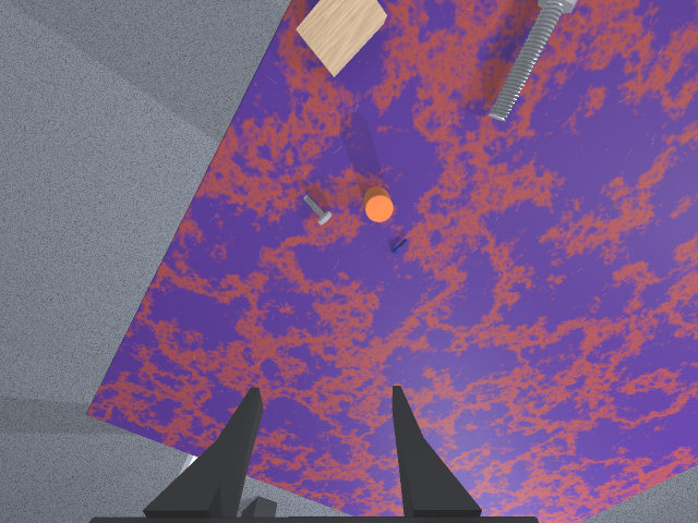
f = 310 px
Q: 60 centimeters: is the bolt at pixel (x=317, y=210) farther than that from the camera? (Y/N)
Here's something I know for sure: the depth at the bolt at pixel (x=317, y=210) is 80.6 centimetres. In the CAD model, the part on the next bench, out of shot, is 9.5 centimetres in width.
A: Y
